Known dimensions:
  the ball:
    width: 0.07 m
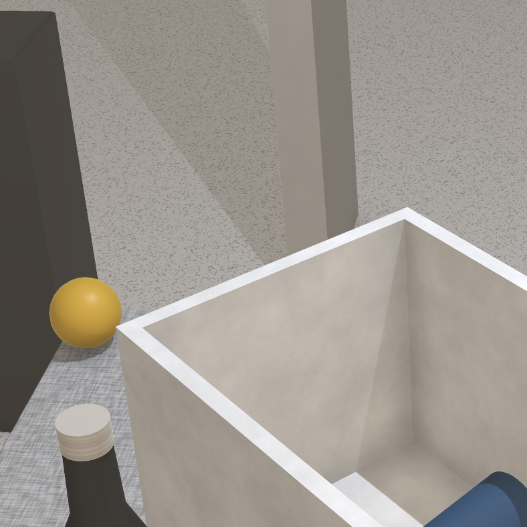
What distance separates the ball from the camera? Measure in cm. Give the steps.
True size = 7.0 cm (your figure)
Edge pixels: (49, 312), (121, 312)
Size in pixels = 121 − 49 = 72 px
Focal length ≈ 1530 px
Depth = focal length × true size ÷ size in pixels = 1530 × 7.0 ÷ 72 = 148.8 cm
